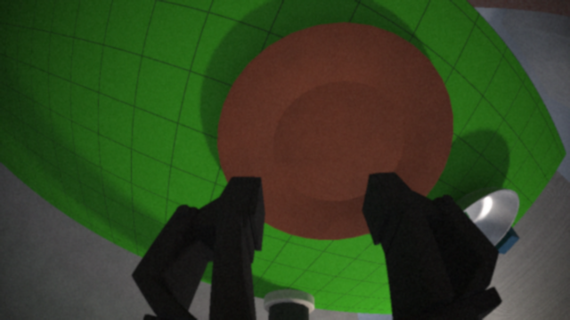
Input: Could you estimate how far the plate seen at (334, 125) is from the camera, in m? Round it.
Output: 0.19 metres
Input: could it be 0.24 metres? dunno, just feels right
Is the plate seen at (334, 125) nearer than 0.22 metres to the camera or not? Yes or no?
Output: yes
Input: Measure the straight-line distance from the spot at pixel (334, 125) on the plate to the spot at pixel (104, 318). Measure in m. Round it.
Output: 0.61 metres
